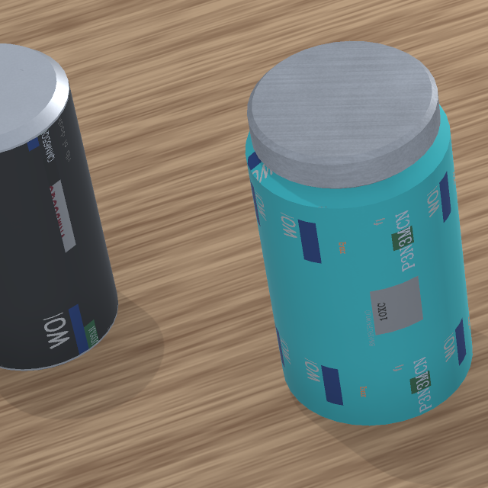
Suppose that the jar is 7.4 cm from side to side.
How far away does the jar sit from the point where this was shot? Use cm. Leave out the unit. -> 95.1
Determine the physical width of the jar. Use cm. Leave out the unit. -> 7.4
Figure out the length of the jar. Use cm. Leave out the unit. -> 14.9
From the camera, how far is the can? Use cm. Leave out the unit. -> 100.5
